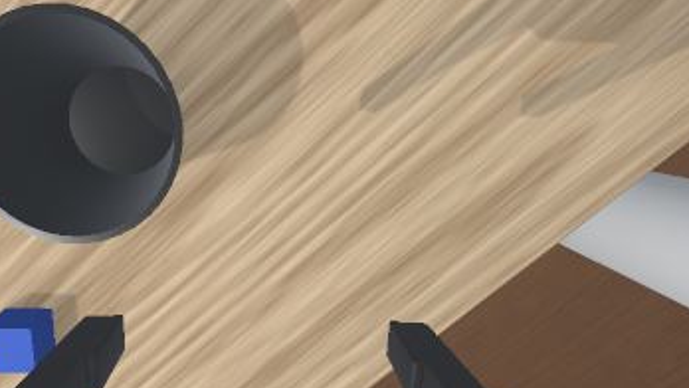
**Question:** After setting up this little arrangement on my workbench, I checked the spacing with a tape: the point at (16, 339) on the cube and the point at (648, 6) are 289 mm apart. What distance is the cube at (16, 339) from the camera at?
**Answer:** 183 mm

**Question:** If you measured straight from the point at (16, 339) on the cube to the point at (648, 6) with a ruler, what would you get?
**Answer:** 289 mm

